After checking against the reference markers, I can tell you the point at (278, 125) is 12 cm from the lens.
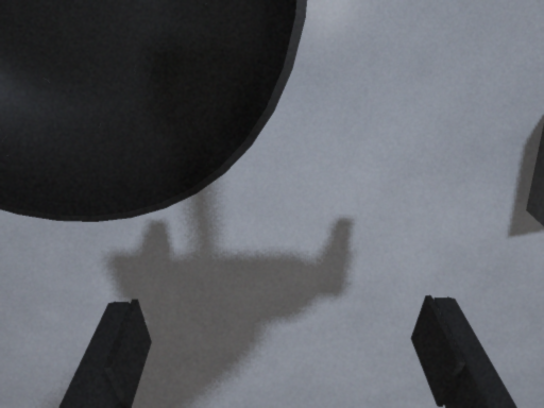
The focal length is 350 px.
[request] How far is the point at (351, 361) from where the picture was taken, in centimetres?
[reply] 19.9
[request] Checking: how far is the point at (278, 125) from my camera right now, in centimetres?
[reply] 12
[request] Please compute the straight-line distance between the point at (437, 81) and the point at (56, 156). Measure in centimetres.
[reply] 12.3
